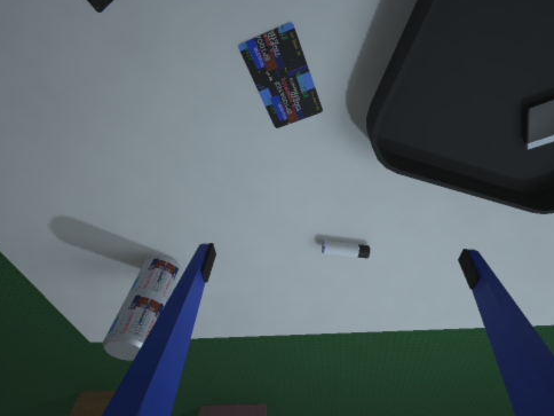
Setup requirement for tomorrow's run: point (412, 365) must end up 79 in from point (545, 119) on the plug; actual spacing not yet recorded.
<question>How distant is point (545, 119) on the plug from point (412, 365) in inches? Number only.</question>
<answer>100</answer>
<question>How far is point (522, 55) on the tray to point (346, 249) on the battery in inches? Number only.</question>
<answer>11</answer>
